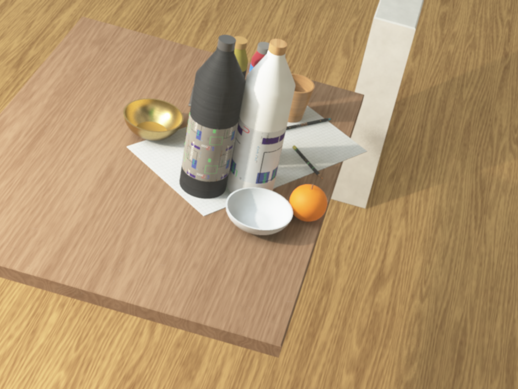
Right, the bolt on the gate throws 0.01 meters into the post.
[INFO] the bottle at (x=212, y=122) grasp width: 0.09 meters
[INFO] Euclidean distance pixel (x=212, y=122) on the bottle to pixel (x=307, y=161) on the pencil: 0.3 meters
